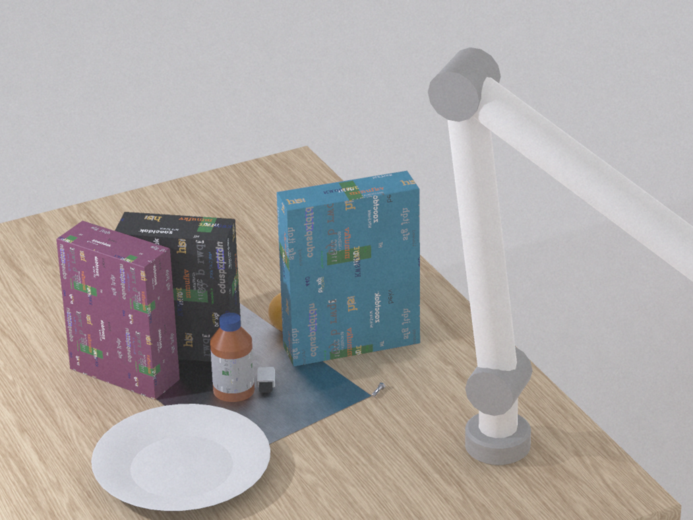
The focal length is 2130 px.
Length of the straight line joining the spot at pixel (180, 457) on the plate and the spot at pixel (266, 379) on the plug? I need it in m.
0.21 m.
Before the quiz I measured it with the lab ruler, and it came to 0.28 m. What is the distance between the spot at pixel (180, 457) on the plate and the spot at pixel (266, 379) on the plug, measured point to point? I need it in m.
0.28 m.
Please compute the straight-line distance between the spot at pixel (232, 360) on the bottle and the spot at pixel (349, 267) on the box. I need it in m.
0.29 m.
